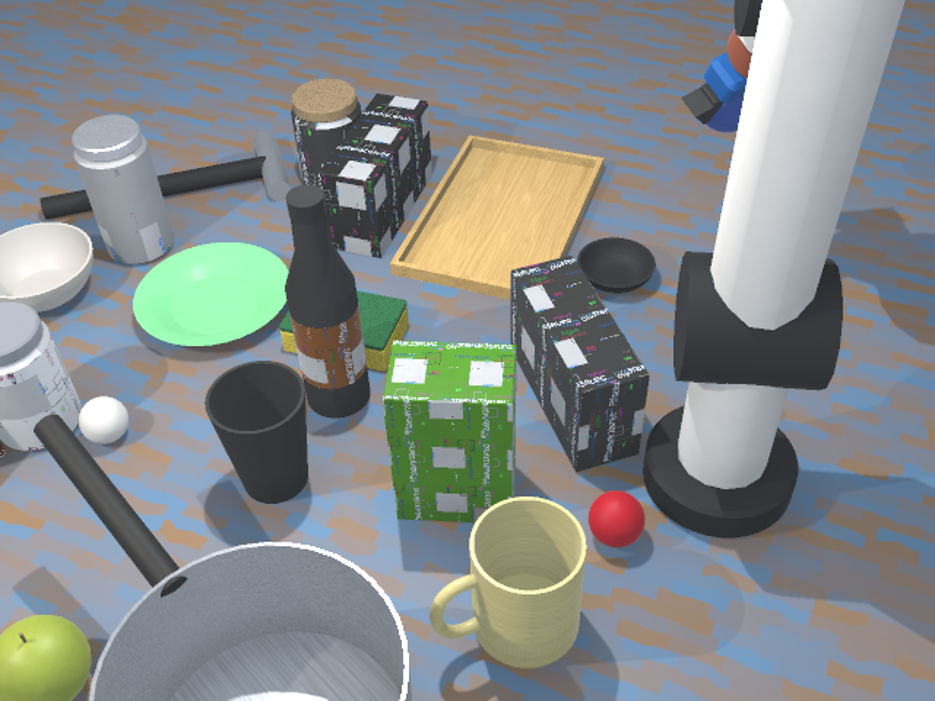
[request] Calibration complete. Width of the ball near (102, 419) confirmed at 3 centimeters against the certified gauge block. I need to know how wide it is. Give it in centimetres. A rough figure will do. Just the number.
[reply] 3
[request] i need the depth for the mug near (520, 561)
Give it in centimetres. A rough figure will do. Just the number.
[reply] 60
